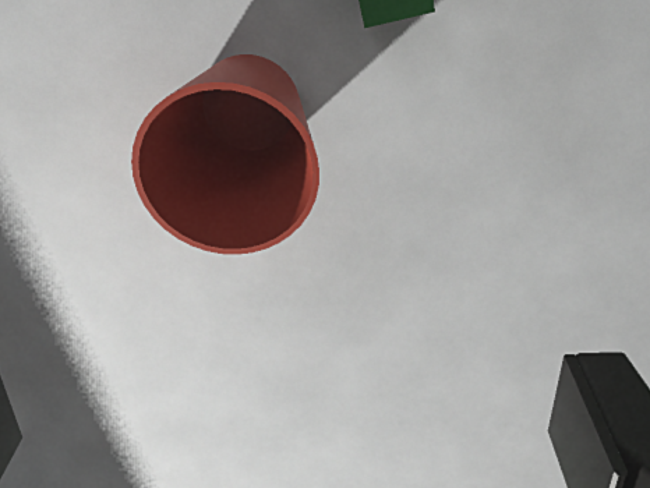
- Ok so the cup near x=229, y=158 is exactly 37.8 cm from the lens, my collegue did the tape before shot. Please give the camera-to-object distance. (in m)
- 0.378 metres
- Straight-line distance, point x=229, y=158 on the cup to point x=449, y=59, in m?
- 0.134 metres
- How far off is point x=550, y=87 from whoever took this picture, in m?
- 0.374 metres
